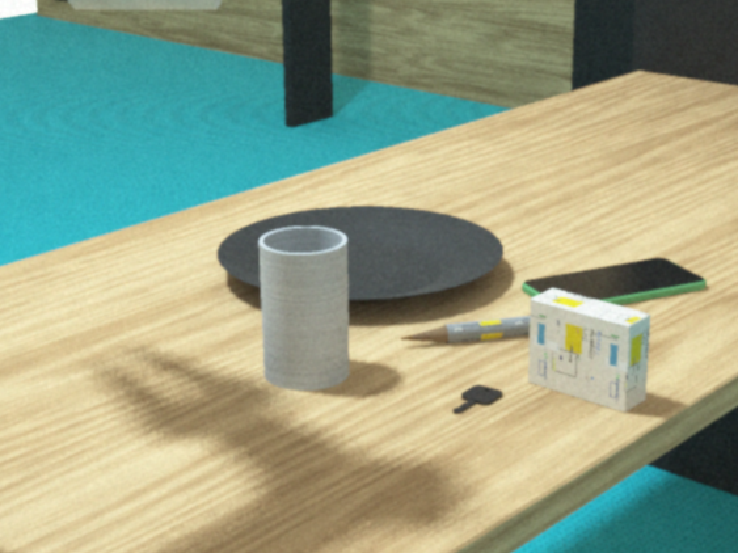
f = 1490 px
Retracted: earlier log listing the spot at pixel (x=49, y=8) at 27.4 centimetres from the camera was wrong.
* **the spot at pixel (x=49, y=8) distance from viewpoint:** 610.7 centimetres
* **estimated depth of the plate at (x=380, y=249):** 140.7 centimetres
